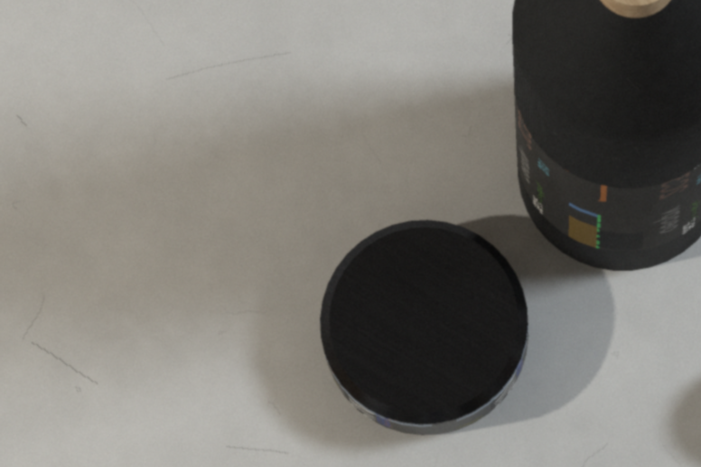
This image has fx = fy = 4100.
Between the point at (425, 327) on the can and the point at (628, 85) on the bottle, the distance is 0.24 meters.
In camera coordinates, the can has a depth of 1.67 meters.
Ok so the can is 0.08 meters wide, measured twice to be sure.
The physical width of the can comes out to 0.08 meters.
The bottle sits 1.38 meters from the camera.
